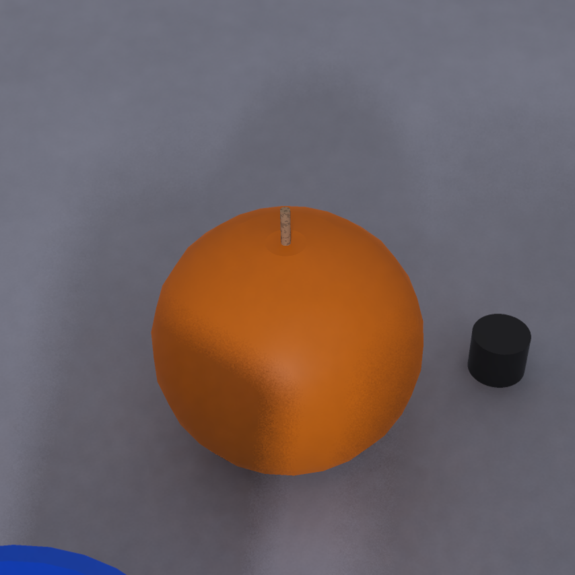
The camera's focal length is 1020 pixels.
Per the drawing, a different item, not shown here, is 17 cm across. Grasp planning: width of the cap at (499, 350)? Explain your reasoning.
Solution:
Distance from the camera ≈ 30.3 cm
Edge pixels: (470, 345), (527, 355)
Size in the image = sqrt((527 - 470)^2 + (355 - 345)^2) = 58 px
Physical size = distance from the camera * size in the image / focal length = 30.3 * 58 / 1020 = 1.7 cm
